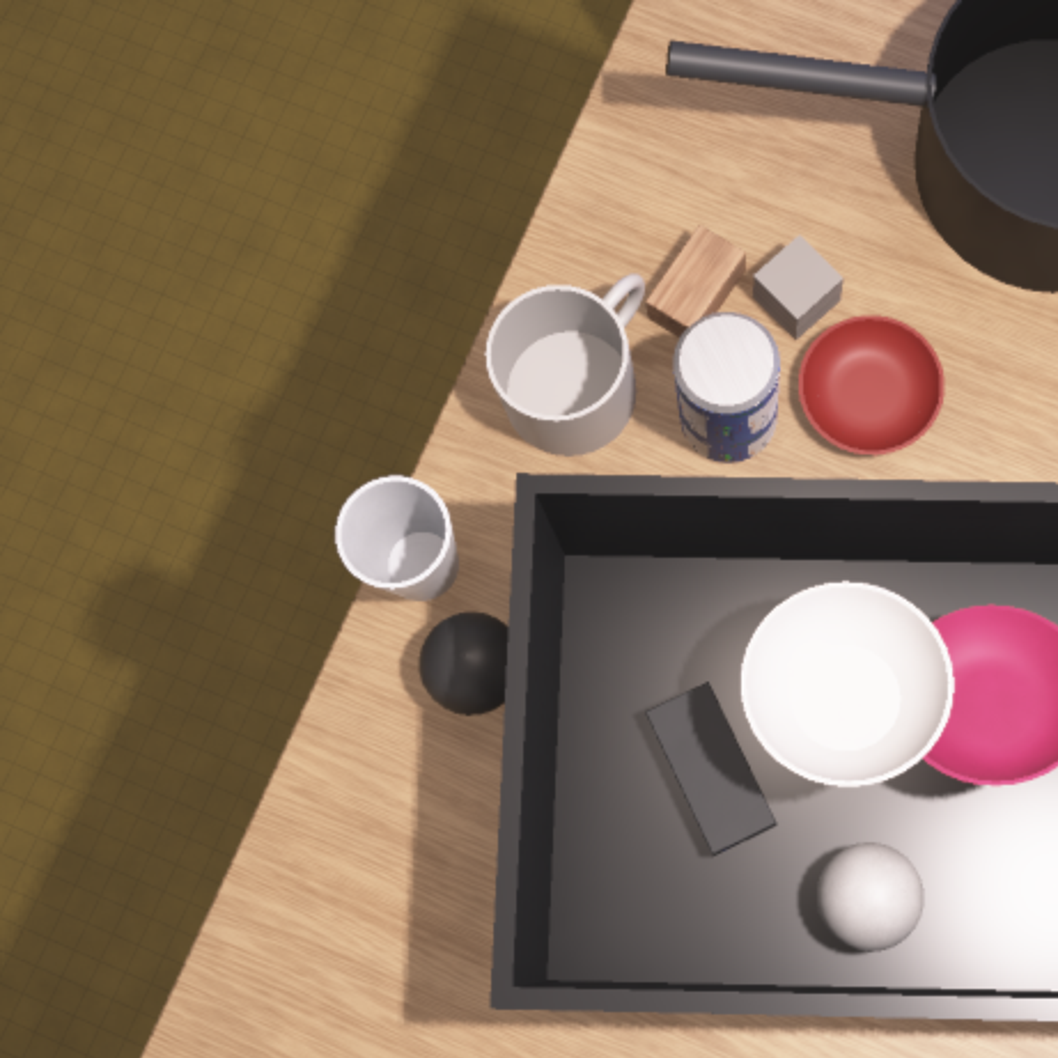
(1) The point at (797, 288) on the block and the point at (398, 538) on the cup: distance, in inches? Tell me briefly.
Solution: Straight line: 12.4 inches.
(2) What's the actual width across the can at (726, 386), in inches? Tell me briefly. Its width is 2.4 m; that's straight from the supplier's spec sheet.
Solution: Roughly 2.4 inches. The 2.4 m figure must have the wrong number or unit.
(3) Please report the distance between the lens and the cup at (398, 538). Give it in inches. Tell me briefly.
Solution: 45.8 inches.
